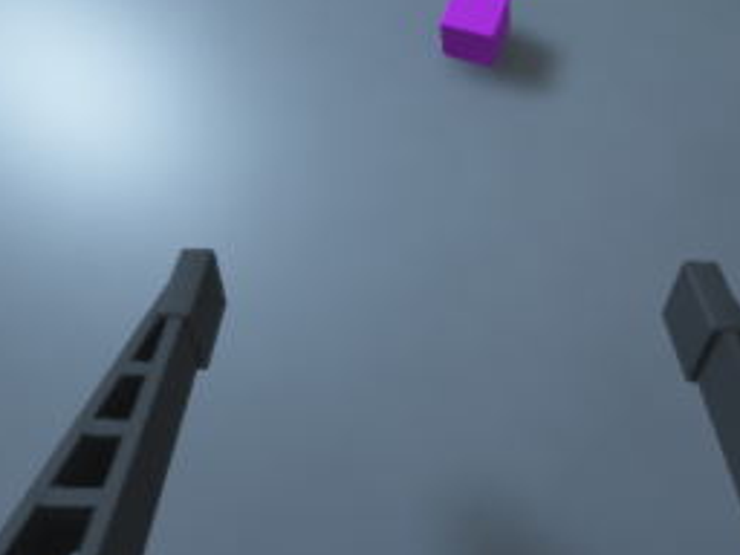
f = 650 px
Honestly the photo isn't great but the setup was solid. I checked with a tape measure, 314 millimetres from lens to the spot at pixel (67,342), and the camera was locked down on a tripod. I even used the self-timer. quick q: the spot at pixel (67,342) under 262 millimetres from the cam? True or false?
False.
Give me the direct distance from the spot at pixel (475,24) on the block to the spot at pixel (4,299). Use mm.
I get 260 millimetres.
